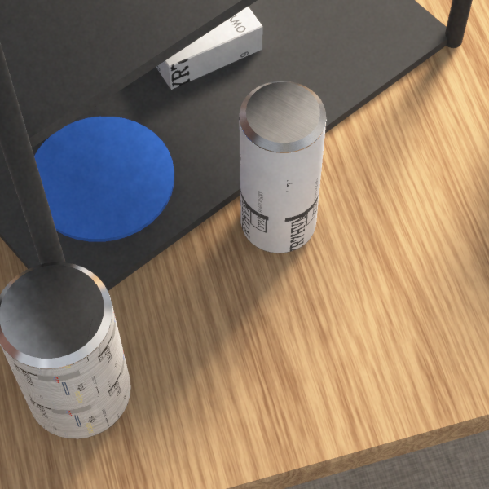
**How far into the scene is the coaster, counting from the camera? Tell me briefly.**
Looks like 0.815 m.

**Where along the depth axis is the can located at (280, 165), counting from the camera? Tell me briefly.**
0.701 m, roughly.

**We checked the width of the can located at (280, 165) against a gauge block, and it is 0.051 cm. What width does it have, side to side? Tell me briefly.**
0.051 cm can't be right. It looks like about 0.051 m.

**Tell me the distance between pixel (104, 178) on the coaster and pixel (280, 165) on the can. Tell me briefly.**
That's roughly 0.169 m.

